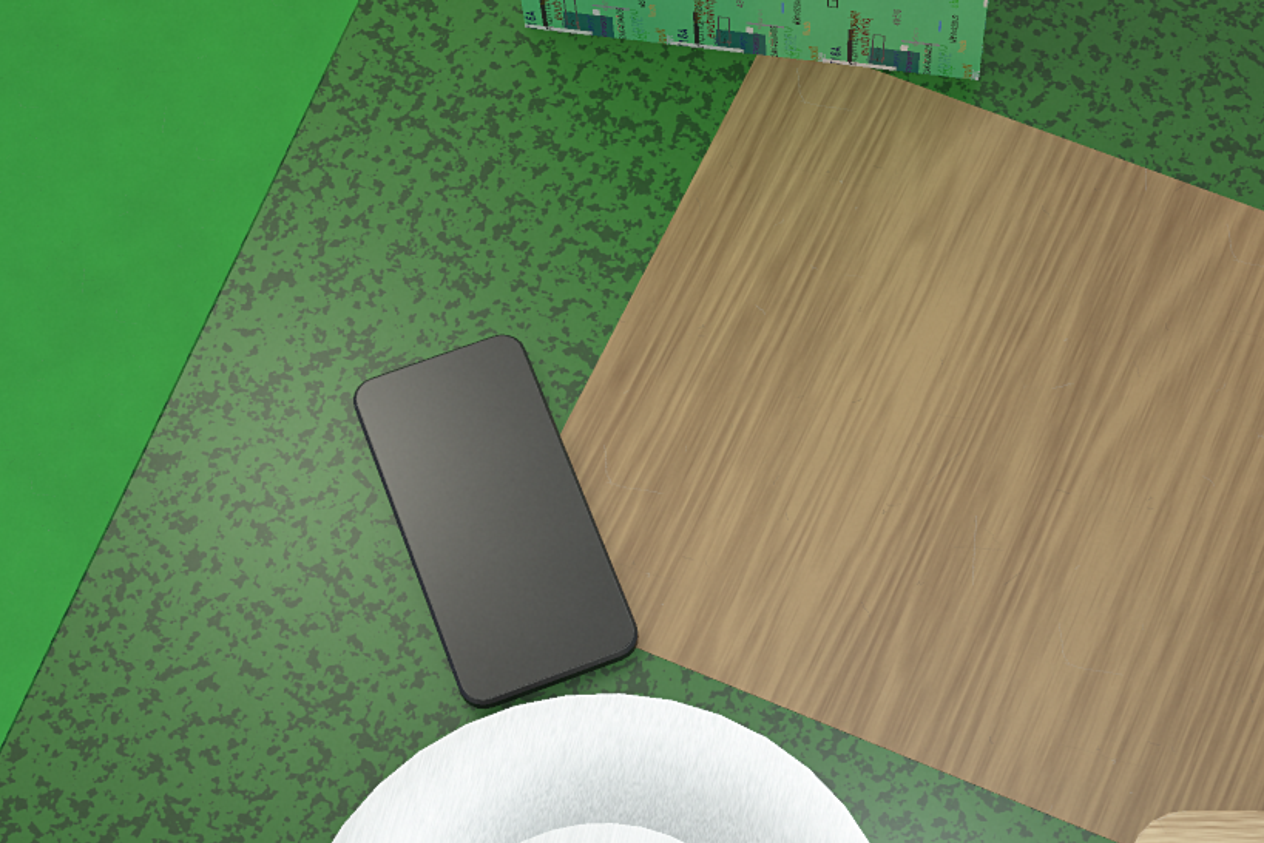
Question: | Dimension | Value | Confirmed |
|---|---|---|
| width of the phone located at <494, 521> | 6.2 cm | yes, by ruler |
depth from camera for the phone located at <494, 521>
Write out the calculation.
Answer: Physical span ≈ 6.2 cm (from the question)
Endpoints: (407, 552), (581, 487)
Apparent span = √((581 - 407)² + (552 - 487)²) = 186 px
Focal length ≈ 2660 px
Distance = focal length × physical span / apparent span = 2660 × 6.2 / 186 = 88.7 cm
